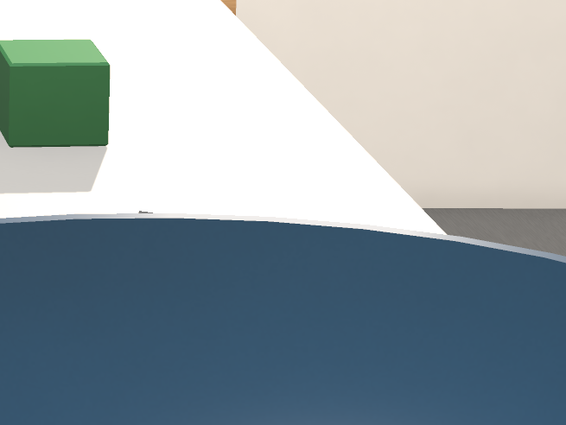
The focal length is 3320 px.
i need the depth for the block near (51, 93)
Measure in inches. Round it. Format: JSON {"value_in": 30}
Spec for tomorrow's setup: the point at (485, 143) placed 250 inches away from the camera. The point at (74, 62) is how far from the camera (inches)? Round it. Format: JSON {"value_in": 30}
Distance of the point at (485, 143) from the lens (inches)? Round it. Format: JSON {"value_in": 154}
